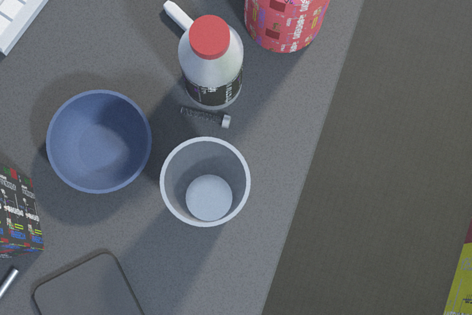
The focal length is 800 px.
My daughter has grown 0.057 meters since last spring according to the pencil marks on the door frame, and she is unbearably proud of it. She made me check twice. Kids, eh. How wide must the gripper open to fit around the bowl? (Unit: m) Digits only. 0.087
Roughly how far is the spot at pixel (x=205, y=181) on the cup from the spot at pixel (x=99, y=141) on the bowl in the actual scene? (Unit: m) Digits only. 0.099
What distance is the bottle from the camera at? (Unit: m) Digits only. 0.593
